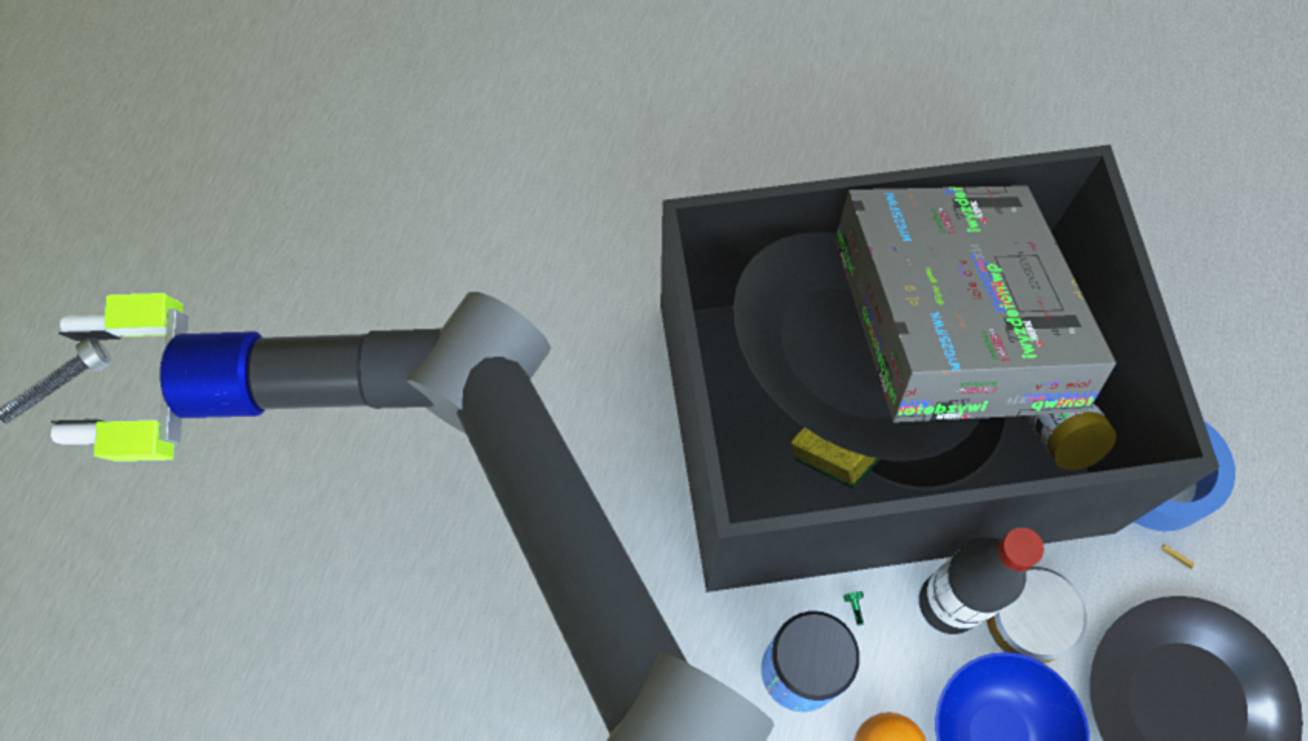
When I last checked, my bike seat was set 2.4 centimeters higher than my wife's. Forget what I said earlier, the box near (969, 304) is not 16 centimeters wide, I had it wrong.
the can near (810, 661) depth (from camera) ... 96 centimeters
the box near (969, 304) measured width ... 17.8 centimeters
